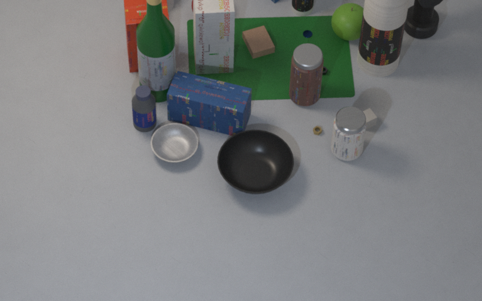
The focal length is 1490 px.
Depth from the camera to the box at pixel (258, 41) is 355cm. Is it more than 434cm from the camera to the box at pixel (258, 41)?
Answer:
no
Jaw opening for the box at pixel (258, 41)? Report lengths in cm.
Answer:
6cm wide.
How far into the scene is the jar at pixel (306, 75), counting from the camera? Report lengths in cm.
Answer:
The camera is 337cm from the jar at pixel (306, 75).
